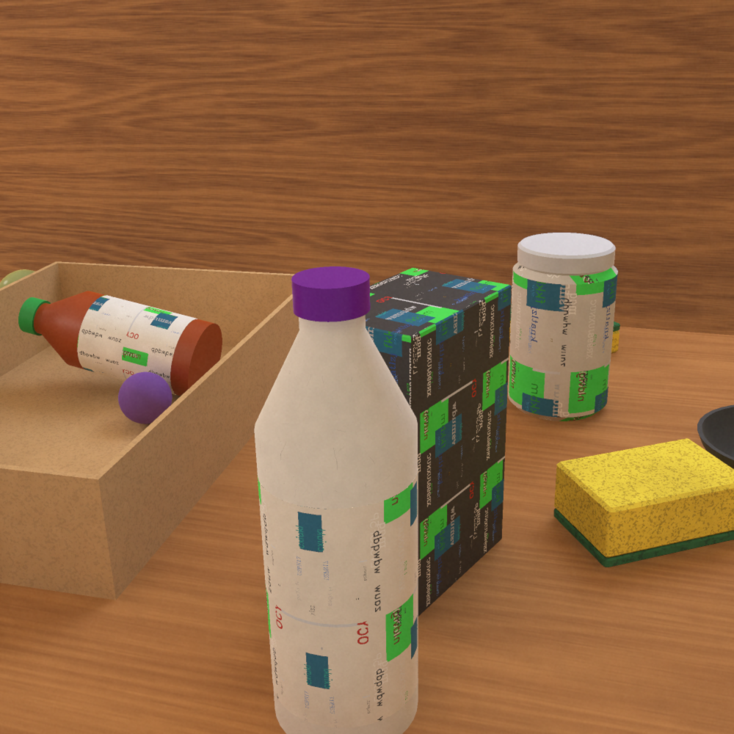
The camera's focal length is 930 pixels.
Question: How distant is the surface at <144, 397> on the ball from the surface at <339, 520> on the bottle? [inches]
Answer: 14.4 in

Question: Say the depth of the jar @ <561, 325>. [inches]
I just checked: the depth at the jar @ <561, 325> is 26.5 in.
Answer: 26.5 in

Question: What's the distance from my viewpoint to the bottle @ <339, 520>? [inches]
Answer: 14.1 in

